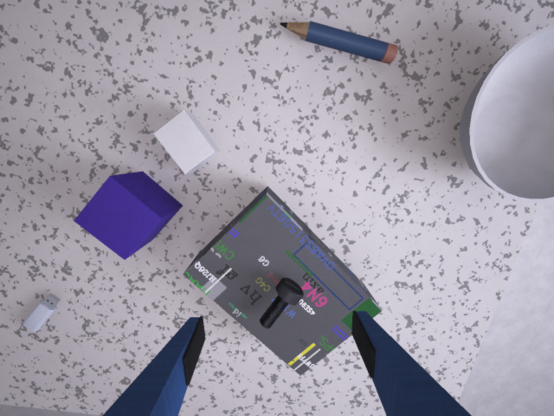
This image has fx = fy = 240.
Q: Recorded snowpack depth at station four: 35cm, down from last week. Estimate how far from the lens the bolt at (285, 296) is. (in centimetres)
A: Its depth is about 19.6cm.
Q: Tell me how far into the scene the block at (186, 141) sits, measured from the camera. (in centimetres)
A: The depth is 20.9cm.
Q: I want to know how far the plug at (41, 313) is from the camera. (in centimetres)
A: Looks like 26.4cm.
